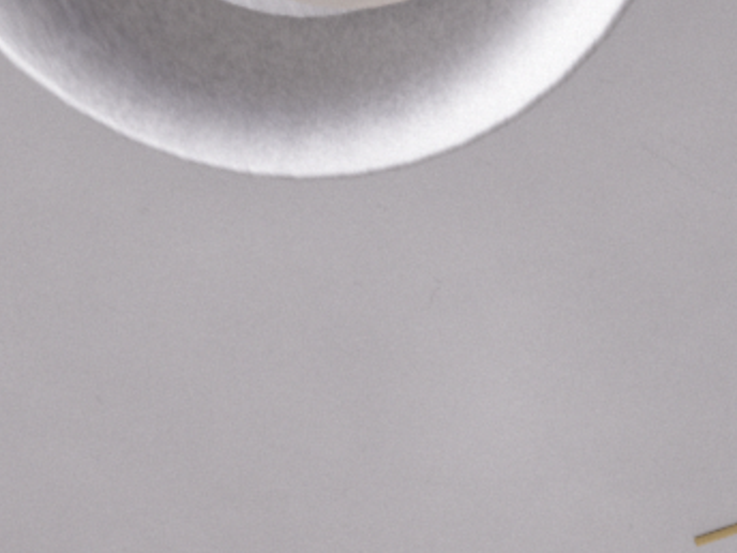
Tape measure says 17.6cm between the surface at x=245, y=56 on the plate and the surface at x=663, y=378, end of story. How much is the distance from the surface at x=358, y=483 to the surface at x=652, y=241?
14.3cm.
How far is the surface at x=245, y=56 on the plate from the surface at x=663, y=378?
17.6cm.
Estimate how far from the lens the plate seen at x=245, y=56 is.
21.6cm.
